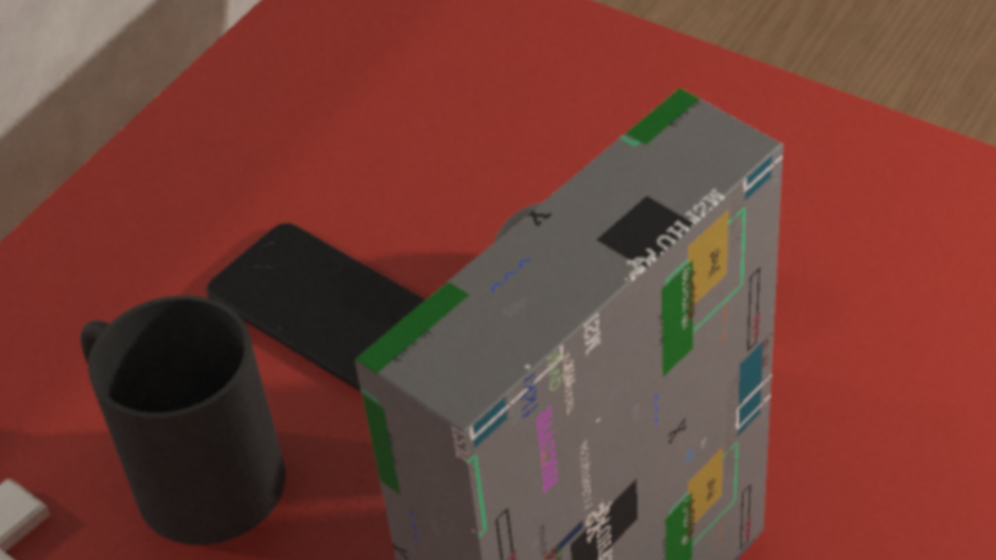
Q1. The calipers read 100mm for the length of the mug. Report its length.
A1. 100mm

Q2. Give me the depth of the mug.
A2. 722mm

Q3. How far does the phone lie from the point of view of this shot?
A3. 847mm

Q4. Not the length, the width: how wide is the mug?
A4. 59mm

